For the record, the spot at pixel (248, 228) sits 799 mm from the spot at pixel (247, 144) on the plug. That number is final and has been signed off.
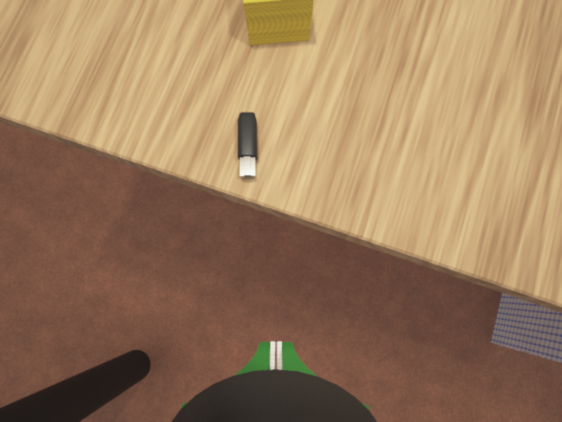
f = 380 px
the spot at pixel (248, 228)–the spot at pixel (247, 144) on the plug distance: 799 mm
